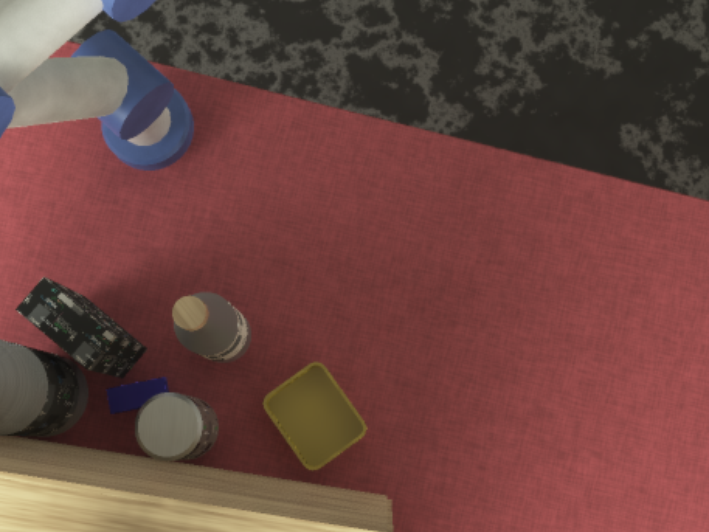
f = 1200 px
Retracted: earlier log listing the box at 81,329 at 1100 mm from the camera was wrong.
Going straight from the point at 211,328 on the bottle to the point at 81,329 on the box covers 129 mm.
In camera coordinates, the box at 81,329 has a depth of 1150 mm.
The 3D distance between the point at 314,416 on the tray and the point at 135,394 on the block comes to 191 mm.
